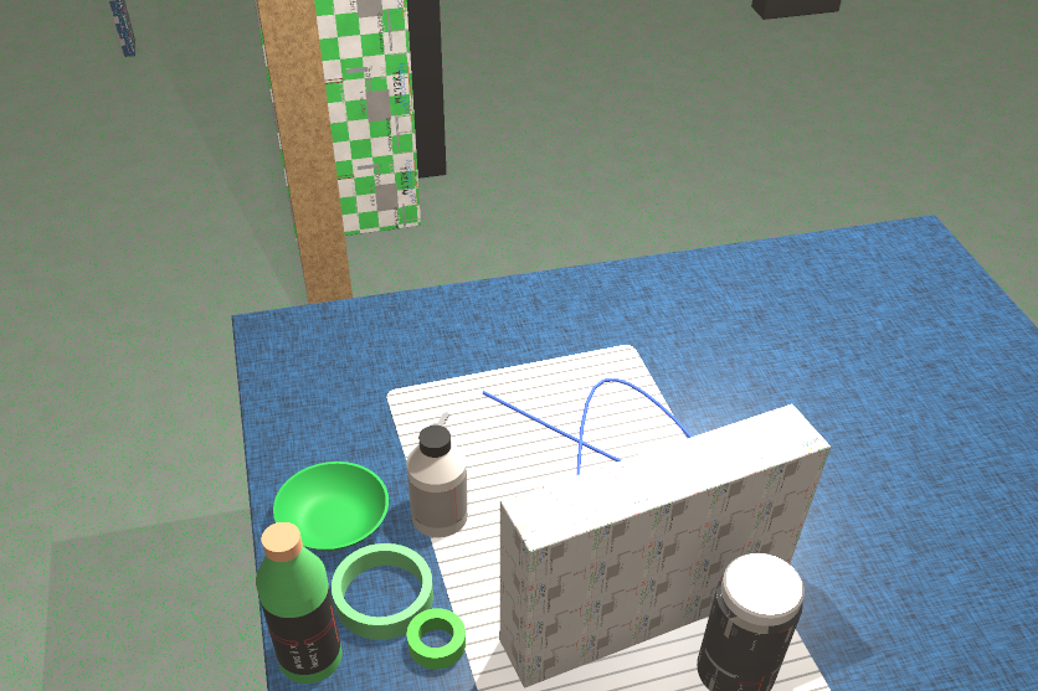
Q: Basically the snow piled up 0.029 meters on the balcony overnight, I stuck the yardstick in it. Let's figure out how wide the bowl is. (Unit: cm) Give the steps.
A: Depth ≈ 102.7 cm
Endpoints: (273, 506), (388, 506)
Size in the image = 388 − 273 = 115 px
Focal length ≈ 1030 px
True size = depth × size in the image / focal length = 102.7 × 115 / 1030 = 11.5 cm
